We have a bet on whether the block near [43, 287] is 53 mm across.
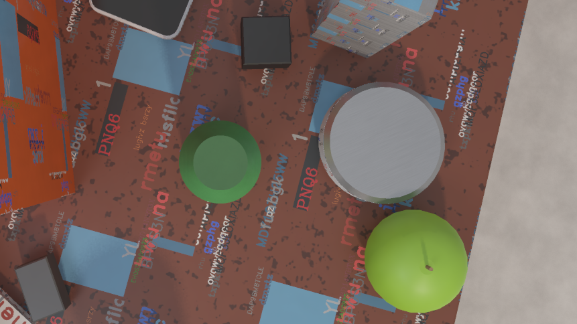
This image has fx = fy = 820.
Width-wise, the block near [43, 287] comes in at 28 mm.
